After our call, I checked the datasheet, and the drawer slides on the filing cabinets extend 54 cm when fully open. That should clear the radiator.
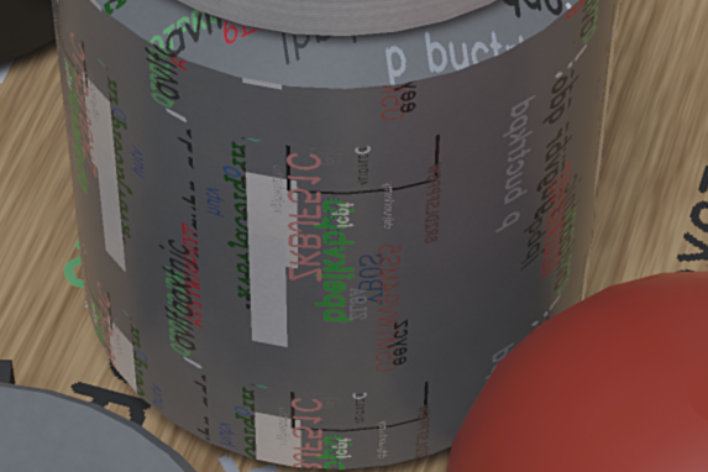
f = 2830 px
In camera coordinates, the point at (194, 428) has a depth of 47 cm.
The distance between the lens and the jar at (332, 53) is 39 cm.
